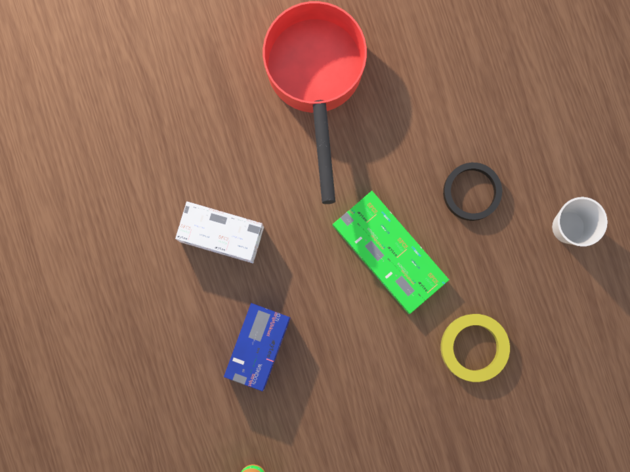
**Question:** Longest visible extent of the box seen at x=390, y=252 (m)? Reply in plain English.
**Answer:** 0.2m or so.

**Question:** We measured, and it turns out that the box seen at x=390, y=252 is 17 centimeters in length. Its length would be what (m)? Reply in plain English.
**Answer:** From what you told me, 0.17m.

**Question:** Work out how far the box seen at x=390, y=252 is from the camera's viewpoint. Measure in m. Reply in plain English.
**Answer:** The camera is 1.69m from the box seen at x=390, y=252.

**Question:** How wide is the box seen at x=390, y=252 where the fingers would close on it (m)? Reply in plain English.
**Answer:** 0.08m wide.

